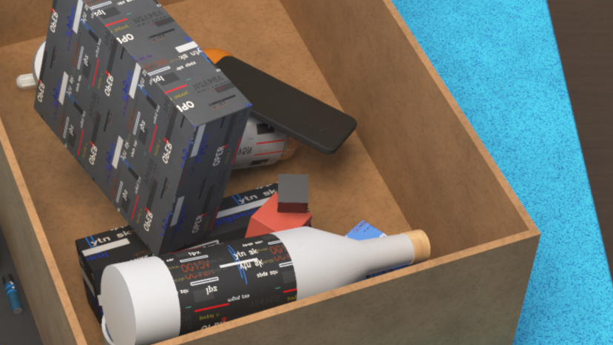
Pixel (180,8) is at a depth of 6 feet.
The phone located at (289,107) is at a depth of 5 feet.
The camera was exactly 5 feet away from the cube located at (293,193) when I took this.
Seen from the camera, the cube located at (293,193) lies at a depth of 5 feet.
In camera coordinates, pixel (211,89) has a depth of 5 feet.
